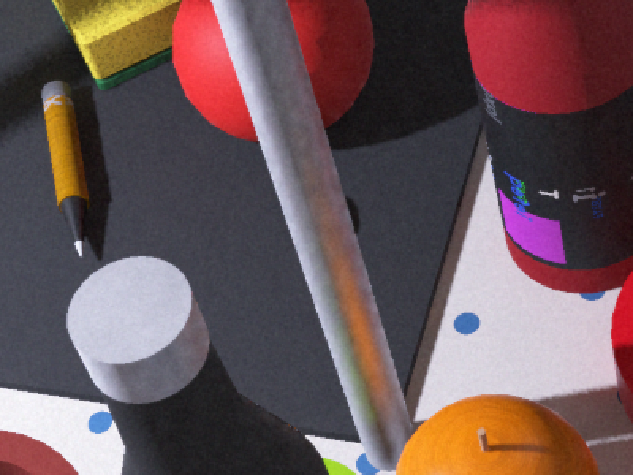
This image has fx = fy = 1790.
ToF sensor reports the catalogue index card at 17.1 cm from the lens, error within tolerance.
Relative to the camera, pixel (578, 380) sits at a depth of 65 cm.
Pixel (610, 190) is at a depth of 62.7 cm.
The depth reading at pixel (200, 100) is 70.7 cm.
